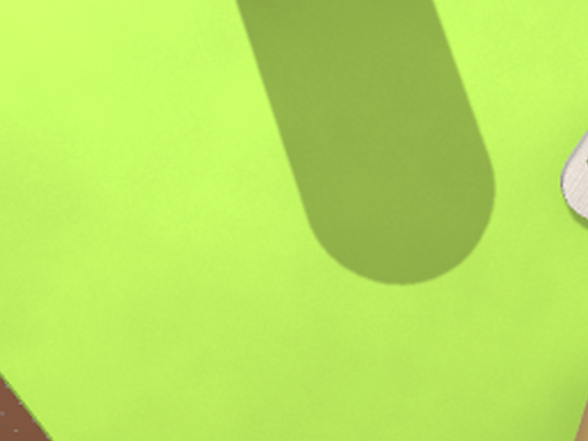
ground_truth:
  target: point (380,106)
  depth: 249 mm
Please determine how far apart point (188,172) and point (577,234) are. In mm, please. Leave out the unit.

110

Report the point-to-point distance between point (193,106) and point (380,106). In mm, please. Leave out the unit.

50

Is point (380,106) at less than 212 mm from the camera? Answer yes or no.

No

